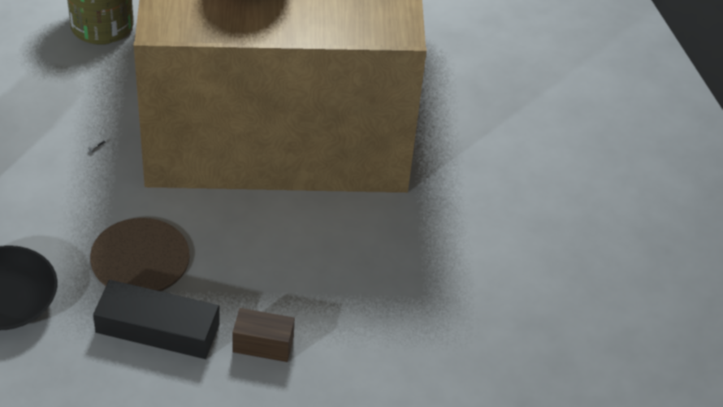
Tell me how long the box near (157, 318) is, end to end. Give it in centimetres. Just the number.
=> 12
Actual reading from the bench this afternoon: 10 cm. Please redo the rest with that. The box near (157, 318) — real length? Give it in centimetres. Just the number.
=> 10
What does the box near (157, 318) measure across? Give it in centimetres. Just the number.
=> 5
